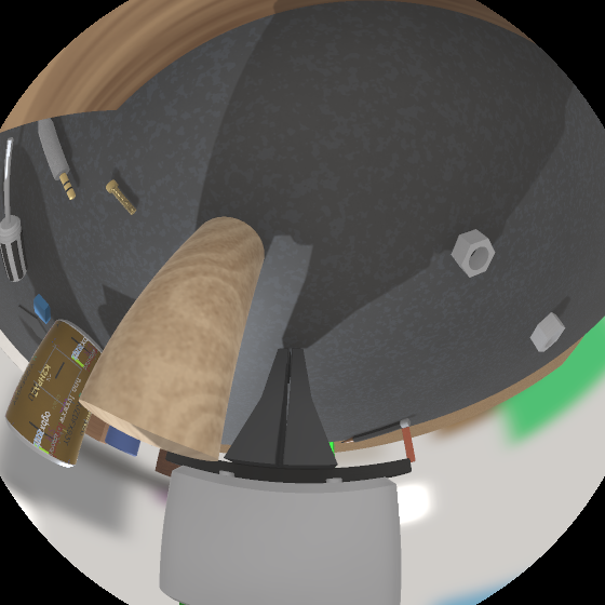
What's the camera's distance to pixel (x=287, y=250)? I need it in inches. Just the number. 2.9
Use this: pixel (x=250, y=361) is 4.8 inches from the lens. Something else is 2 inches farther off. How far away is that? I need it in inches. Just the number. 6.8
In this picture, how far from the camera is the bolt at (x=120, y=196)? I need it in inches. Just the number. 2.1
